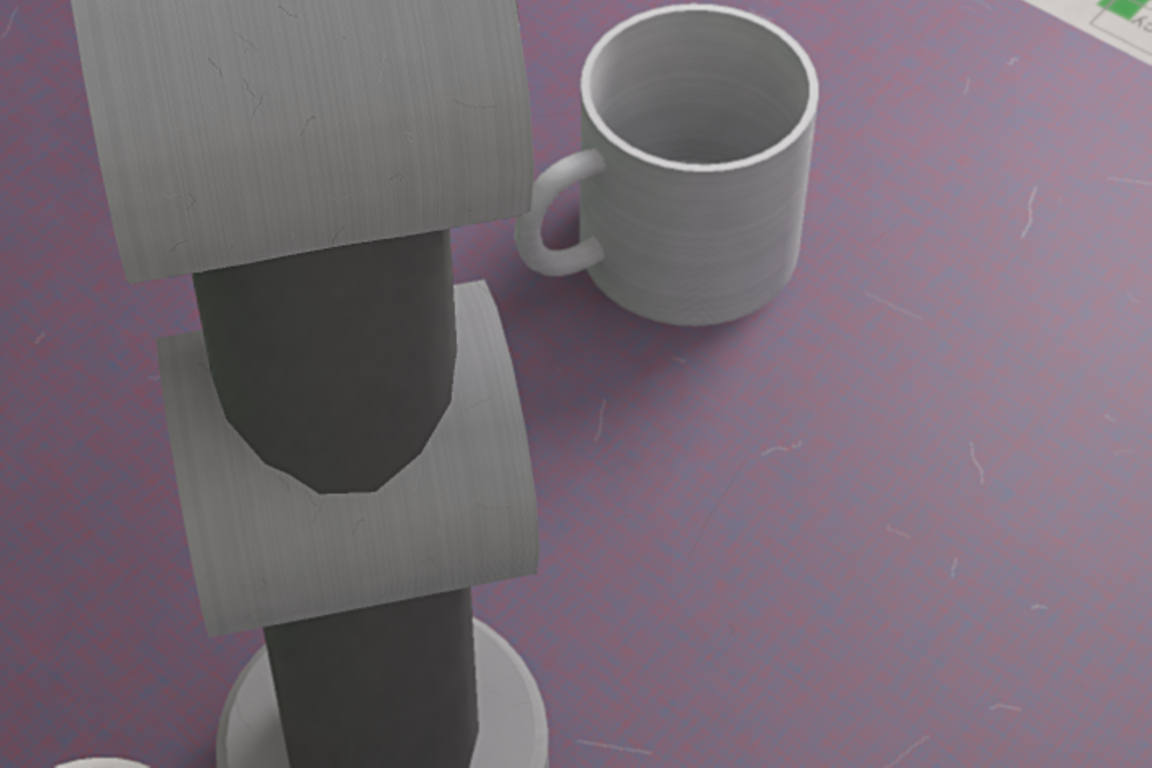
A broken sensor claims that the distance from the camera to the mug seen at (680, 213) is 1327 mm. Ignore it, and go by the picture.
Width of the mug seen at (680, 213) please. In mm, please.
~96 mm

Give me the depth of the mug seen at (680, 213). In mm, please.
~841 mm

